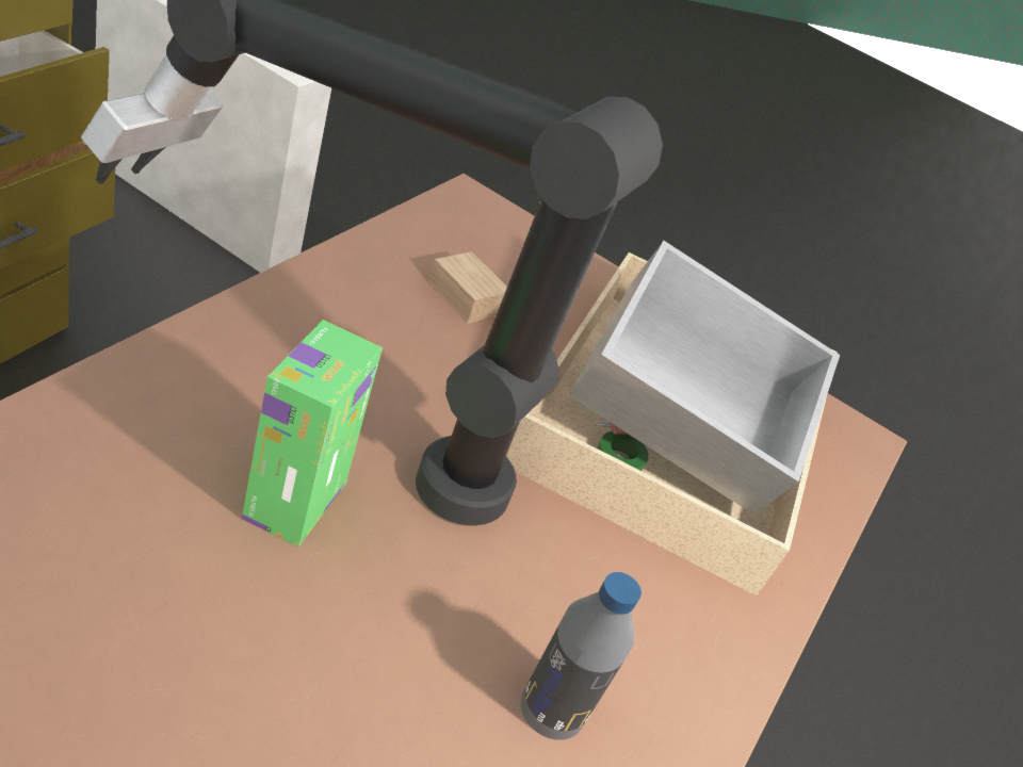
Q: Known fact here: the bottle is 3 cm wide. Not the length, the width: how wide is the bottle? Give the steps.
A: True size = 3.0 cm (from the question)
There's nothing to calculate: the width is 3.0 cm.
